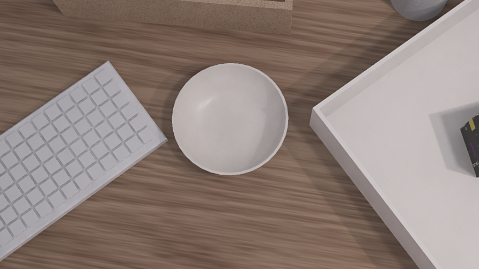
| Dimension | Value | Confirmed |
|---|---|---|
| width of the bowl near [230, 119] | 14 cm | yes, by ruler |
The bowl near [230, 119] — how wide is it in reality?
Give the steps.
Physical size ≈ 14.0 cm (from the question)
No estimate is needed, so the answer is 14.0 cm.
